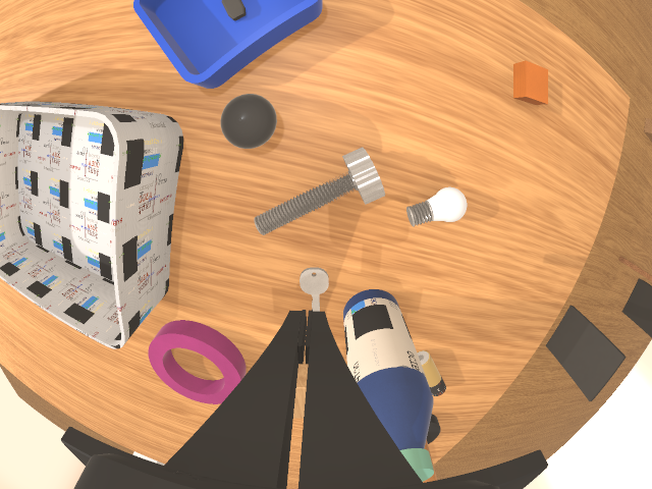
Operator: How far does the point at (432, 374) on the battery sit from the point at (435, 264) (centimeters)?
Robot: 12.7 centimetres
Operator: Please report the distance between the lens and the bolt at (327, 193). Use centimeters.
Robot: 19.4 centimetres
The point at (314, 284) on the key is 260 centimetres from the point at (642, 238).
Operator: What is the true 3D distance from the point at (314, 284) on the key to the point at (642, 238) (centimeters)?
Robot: 260 centimetres
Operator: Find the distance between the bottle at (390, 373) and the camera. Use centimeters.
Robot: 15.6 centimetres
